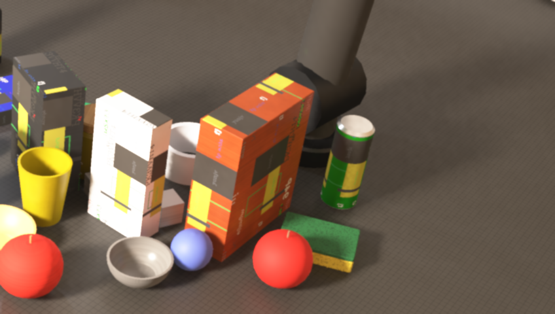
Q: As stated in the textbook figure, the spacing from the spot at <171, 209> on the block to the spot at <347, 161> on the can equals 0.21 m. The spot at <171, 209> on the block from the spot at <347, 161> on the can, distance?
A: 0.21 m.
